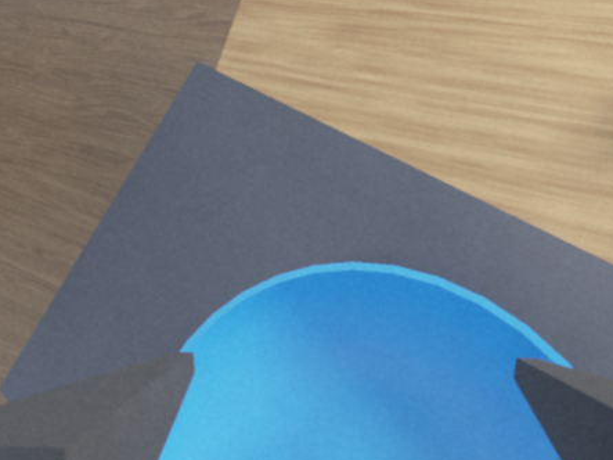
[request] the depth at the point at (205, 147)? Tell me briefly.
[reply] Looks like 9.2 in.
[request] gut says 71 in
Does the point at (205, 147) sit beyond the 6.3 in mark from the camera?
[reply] Yes
